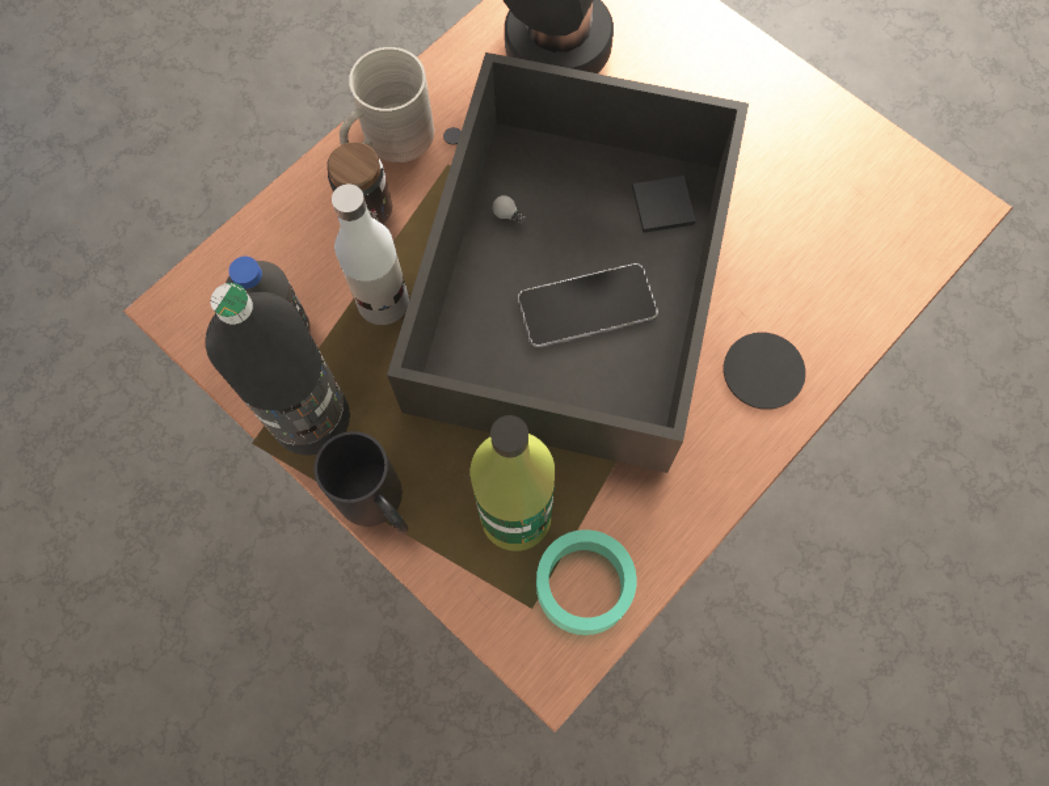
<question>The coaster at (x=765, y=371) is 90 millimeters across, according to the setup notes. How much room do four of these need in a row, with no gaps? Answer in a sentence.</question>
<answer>That comes to 360 millimeters.</answer>
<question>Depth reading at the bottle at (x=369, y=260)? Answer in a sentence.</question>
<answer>That's 1000 millimeters.</answer>
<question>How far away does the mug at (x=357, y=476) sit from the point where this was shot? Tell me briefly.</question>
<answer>1078 millimeters from the camera.</answer>
